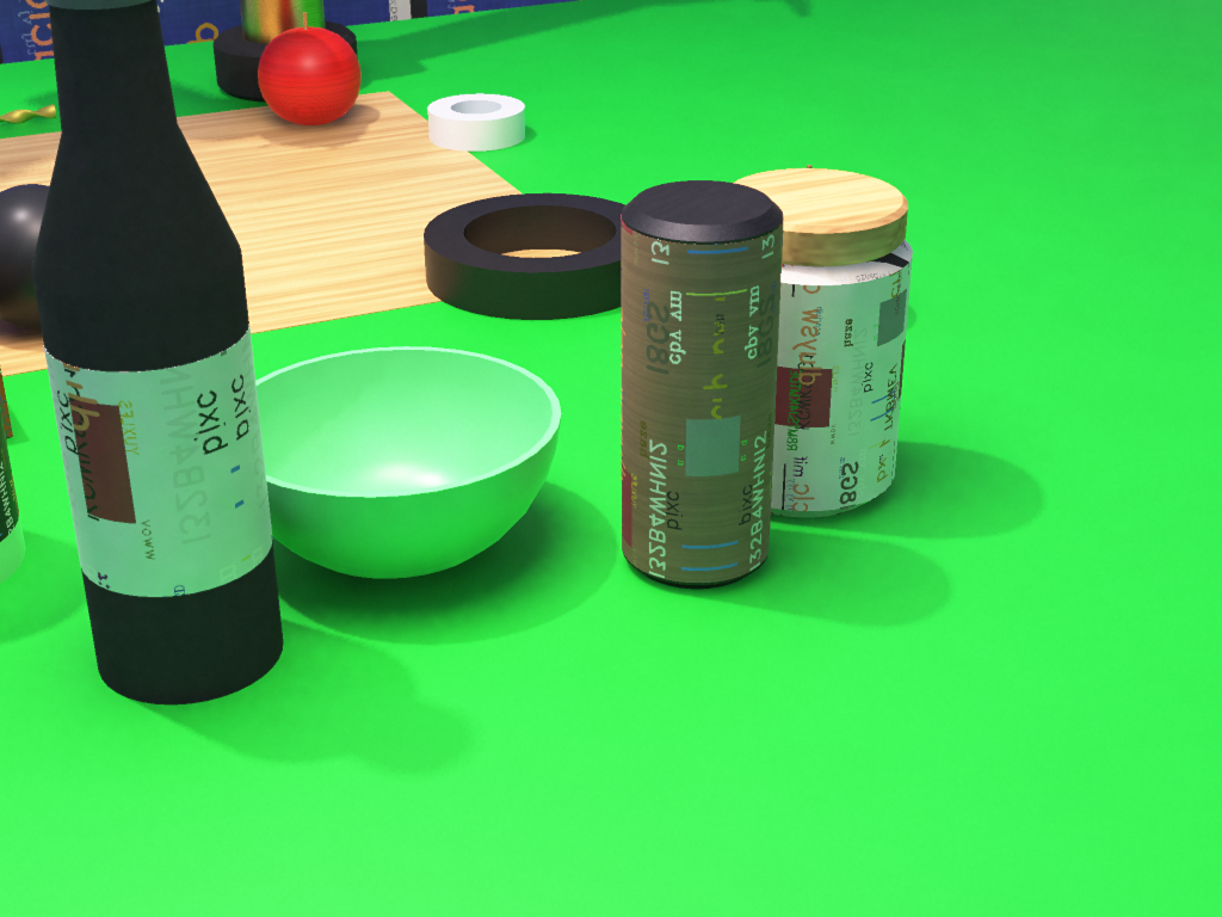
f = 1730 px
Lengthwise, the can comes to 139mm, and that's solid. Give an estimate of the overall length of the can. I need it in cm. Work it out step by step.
Actual size = 13.9 cm (given)
There's nothing to calculate: the length is 13.9 cm.
